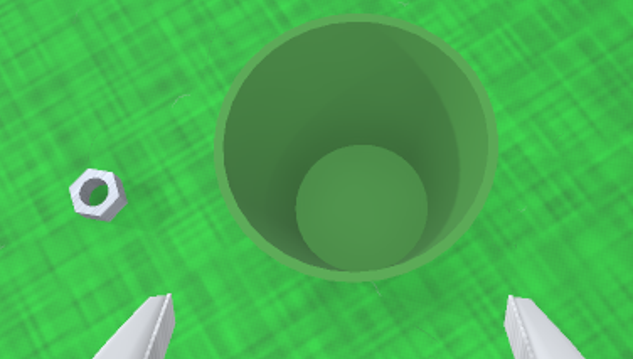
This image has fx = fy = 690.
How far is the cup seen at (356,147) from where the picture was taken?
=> 29.2 cm
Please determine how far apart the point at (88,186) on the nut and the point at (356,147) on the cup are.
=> 11.5 cm
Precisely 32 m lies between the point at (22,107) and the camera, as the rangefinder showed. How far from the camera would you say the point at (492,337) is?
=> 26.8 cm
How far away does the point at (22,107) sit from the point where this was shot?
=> It looks closer to 31.7 cm, so I'd double-check that 32 m.
